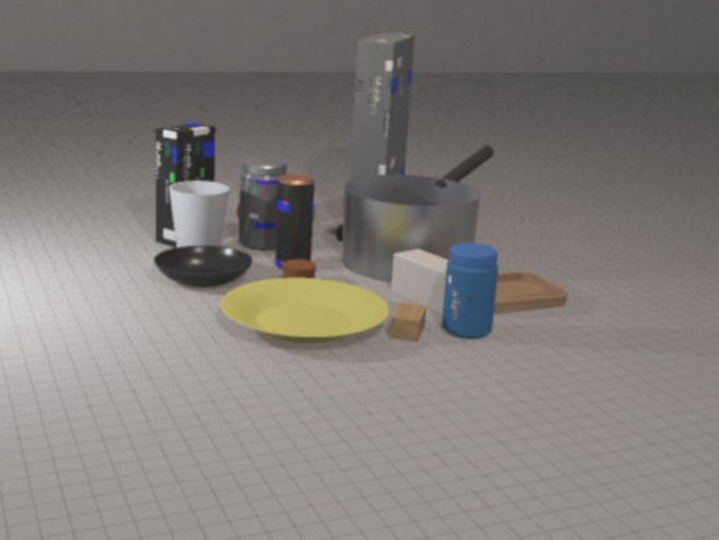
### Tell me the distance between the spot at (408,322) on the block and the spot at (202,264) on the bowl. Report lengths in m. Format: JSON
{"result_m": 0.36}

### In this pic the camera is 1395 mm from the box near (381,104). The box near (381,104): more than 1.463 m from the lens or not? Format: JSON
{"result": false}

